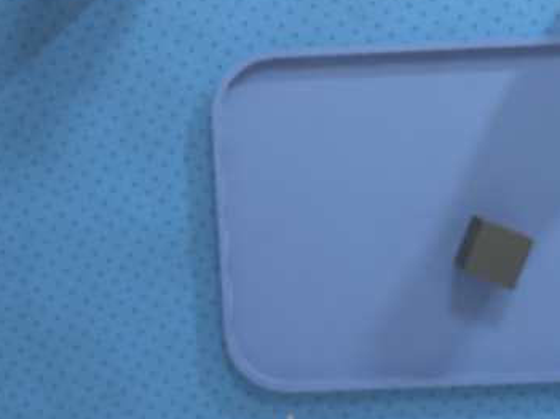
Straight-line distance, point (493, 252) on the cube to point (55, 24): 0.25 meters.
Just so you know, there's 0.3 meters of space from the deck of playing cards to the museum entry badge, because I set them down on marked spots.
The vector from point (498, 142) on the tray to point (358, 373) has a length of 0.14 meters.
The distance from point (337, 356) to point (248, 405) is 0.06 meters.
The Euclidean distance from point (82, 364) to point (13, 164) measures 0.11 meters.
